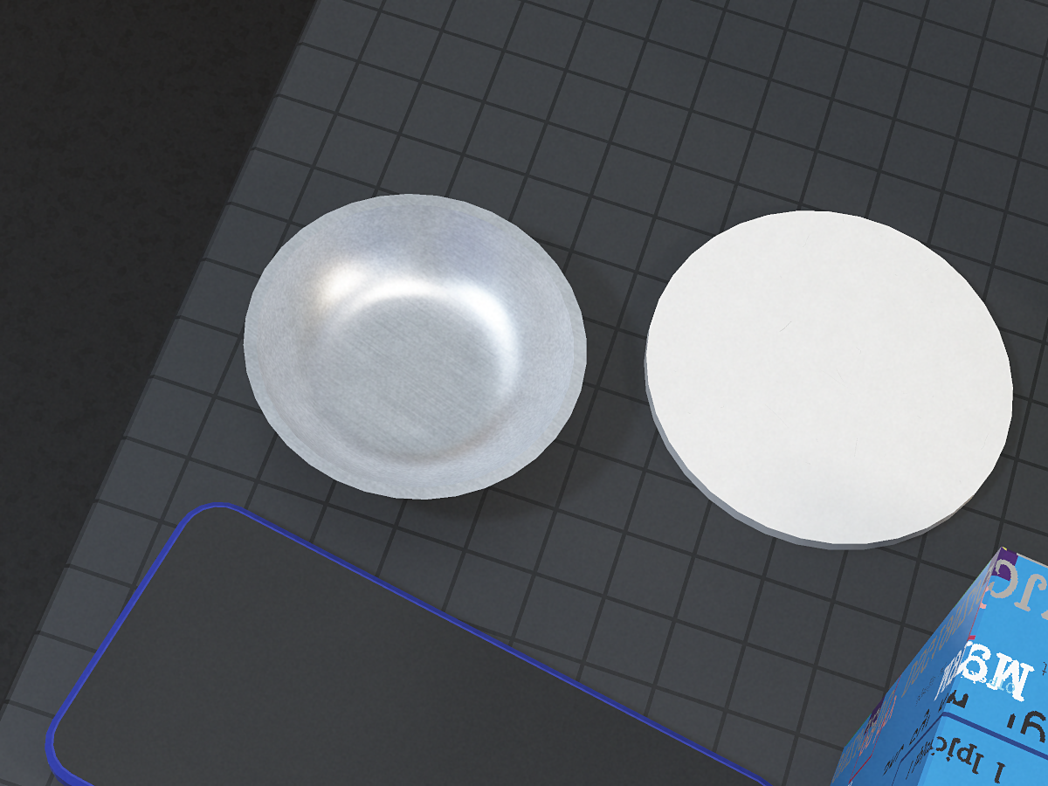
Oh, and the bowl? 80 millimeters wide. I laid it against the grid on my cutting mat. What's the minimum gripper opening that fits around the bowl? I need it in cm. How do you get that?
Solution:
Physical span = 8.0 cm (as stated)
So the width is 8.0 cm.
